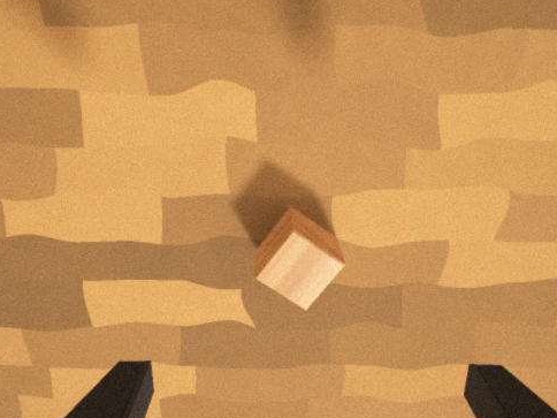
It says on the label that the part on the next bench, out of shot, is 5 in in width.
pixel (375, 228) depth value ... 8.7 in.
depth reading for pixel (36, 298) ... 9.3 in.
